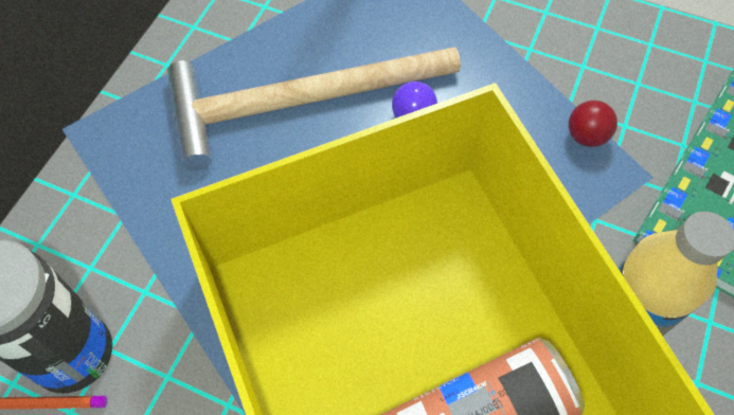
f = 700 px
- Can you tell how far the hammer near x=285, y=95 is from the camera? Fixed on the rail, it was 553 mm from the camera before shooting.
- 553 mm
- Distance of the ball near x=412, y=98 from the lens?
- 534 mm
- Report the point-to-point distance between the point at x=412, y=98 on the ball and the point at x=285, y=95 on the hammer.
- 101 mm
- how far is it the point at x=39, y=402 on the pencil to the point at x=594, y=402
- 360 mm
